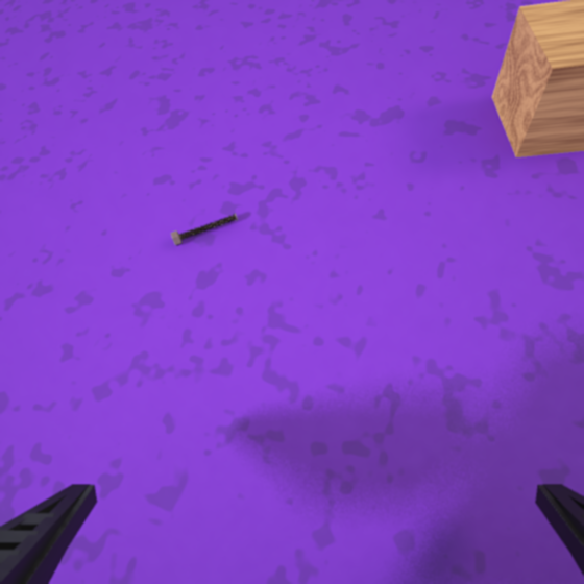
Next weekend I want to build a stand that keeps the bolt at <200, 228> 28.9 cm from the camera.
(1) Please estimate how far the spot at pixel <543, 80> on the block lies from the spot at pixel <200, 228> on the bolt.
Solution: Estimated: 12 cm.
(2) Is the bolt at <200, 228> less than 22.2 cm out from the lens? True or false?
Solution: True
